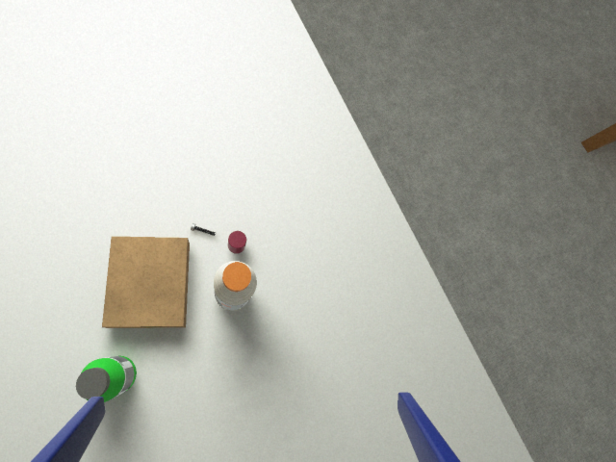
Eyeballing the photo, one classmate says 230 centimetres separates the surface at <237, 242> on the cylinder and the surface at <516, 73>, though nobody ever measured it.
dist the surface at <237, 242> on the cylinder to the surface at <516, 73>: 203.1 centimetres
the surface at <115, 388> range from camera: 39.9 centimetres
